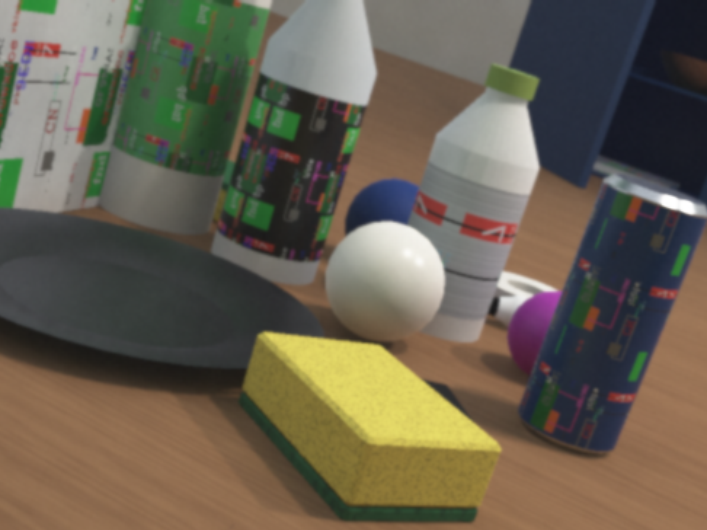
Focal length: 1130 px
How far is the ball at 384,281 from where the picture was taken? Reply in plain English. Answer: Roughly 59.9 centimeters.
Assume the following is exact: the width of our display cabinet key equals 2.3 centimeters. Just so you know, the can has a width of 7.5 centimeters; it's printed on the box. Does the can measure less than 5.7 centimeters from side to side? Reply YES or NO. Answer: NO.
